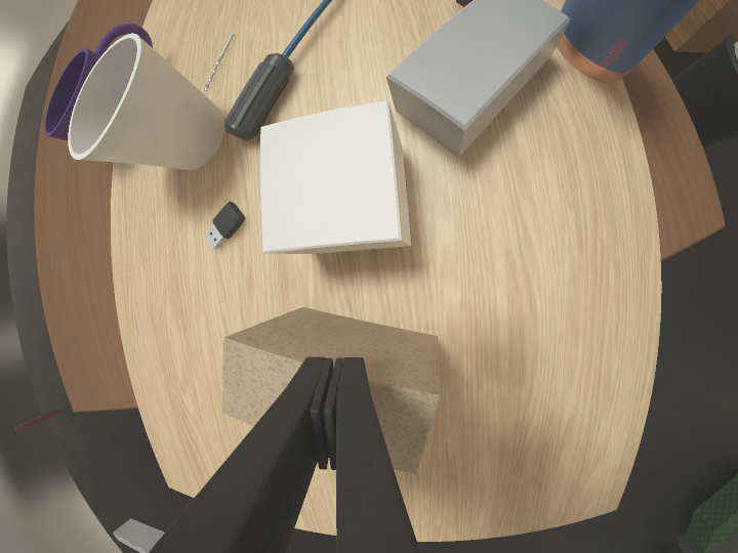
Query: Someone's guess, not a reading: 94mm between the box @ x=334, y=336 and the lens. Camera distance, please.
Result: 128mm.
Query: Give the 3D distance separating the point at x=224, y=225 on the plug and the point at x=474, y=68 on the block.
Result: 159mm.
